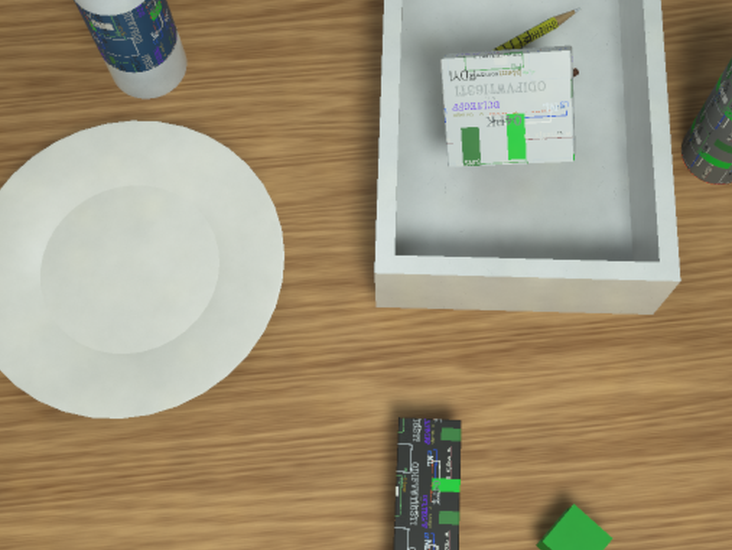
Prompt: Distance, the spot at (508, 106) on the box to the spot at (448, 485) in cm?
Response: 25.2

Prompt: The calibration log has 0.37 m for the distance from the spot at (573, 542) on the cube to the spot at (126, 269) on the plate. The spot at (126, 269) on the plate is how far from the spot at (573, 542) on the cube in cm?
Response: 37

